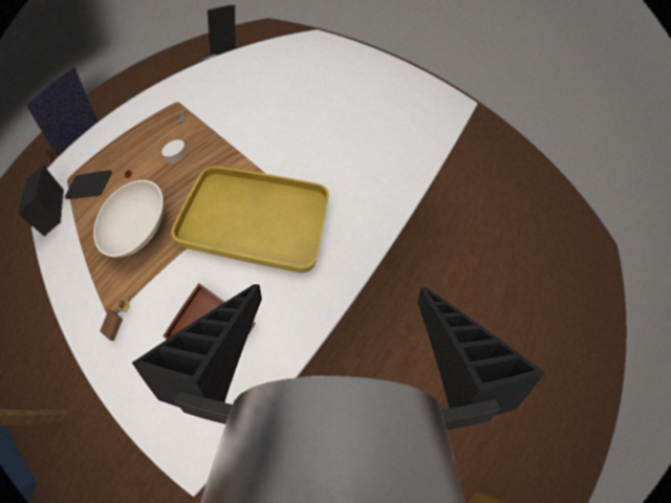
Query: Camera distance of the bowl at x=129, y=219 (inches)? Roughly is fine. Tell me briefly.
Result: Around 13 in.
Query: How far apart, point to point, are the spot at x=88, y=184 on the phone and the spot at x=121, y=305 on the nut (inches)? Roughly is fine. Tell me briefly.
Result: Estimated: 12 in.
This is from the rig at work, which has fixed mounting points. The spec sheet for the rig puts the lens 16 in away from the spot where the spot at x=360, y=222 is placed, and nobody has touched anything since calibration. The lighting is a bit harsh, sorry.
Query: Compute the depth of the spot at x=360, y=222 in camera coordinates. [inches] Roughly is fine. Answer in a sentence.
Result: The depth is 16 in.
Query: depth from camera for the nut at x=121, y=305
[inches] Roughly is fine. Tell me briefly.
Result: 10 in from the camera.
